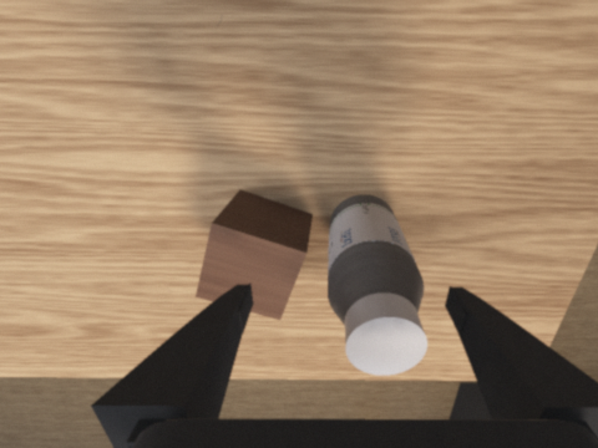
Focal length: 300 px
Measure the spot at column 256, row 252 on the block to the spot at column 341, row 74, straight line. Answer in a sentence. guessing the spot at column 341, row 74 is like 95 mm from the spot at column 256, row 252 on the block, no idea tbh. I get 105 mm.
